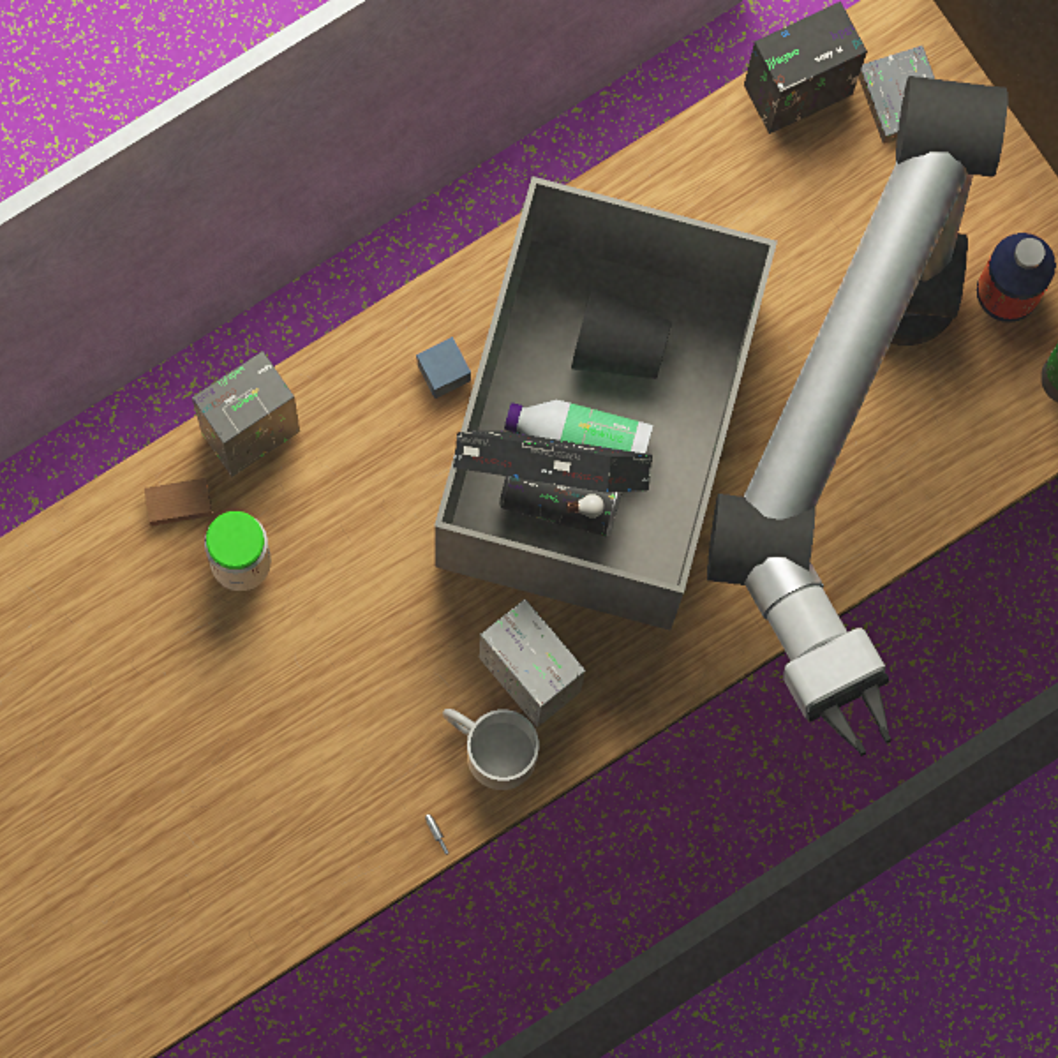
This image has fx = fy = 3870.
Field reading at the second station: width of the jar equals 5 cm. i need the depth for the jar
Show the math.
Real span = 5.0 cm (from the question)
Opposite edges: (208, 559), (267, 542)
Apparent span = sqrt((267 - 208)^2 + (559 - 542)^2) = 61 px
Distance = focal length * real span / apparent span = 3870 * 5.0 / 61 = 317.2 cm
